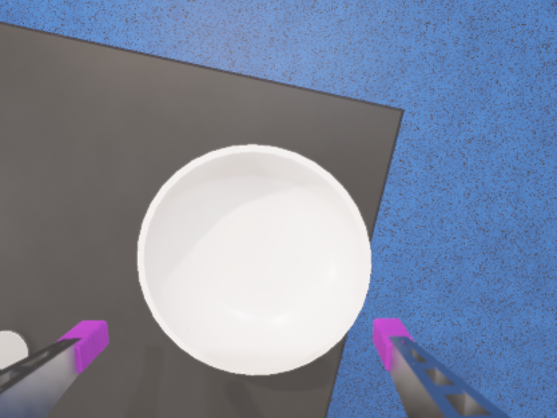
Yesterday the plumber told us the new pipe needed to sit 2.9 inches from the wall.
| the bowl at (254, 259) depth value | 7.5 inches |
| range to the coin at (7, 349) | 8.2 inches |
